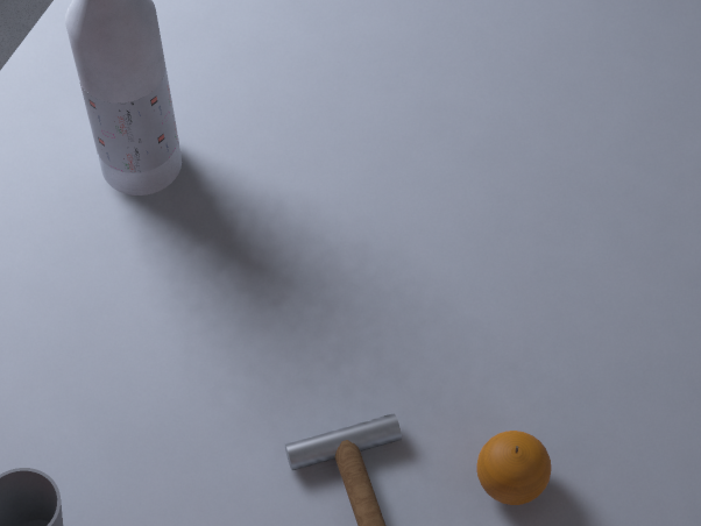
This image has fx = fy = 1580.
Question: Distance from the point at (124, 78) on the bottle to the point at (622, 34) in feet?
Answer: 2ft

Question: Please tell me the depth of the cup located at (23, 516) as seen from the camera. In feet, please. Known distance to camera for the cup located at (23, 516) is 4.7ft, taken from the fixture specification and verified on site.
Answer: 4.7ft

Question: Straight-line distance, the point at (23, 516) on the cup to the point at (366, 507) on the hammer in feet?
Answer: 1ft

